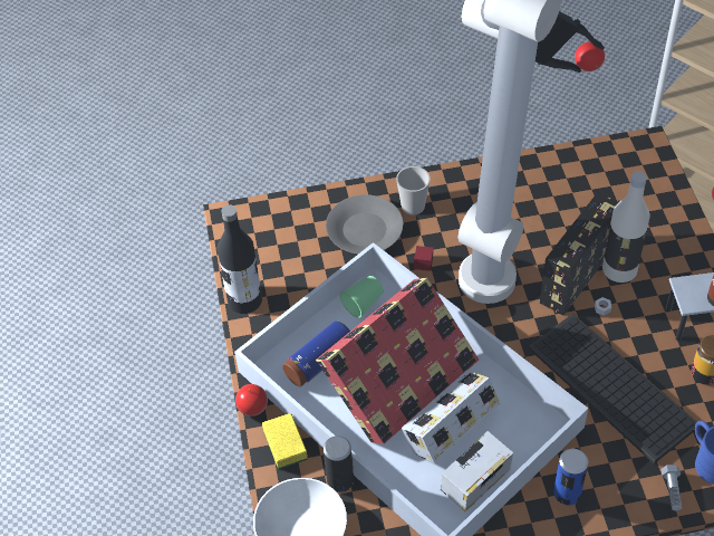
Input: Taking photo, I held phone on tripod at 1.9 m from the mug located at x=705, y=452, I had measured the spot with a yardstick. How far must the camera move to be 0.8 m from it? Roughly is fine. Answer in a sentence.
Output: That comes to 1.1 m.
